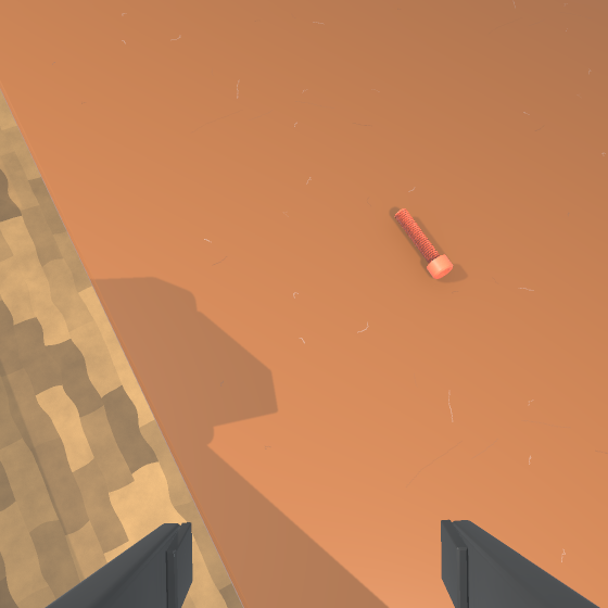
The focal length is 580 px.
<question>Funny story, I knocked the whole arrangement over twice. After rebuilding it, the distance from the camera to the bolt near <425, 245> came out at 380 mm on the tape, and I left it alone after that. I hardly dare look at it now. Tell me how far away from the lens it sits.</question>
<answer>380 mm</answer>
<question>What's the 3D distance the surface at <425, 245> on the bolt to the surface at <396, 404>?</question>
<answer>around 107 mm</answer>
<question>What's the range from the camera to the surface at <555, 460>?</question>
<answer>around 338 mm</answer>
